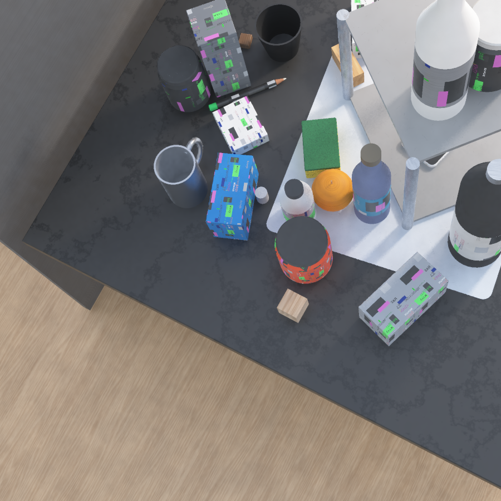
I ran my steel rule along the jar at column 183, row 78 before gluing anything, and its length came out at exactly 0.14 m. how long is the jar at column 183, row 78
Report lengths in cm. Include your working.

Real span ≈ 14.0 cm (your figure)
So the length is 14.0 cm.
